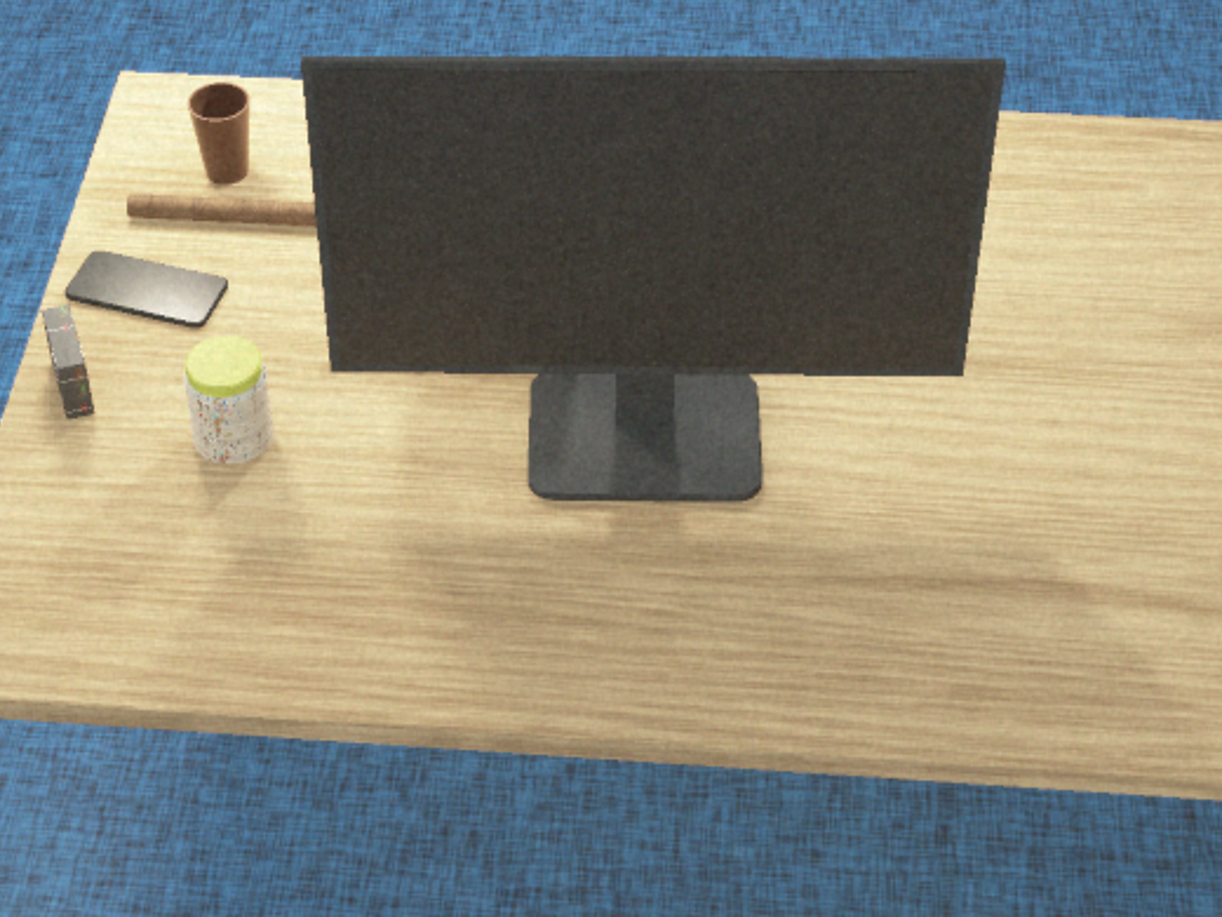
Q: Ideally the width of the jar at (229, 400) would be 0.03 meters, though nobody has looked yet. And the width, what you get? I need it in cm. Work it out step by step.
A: Depth ≈ 240.9 cm
Opposite edges: (189, 404), (268, 394)
Span in the image = sqrt((268 - 189)^2 + (404 - 394)^2) = 80 px
Focal length ≈ 2590 px
Actual span = depth * span in the image / focal length = 240.9 * 80 / 2590 = 7.4 cm
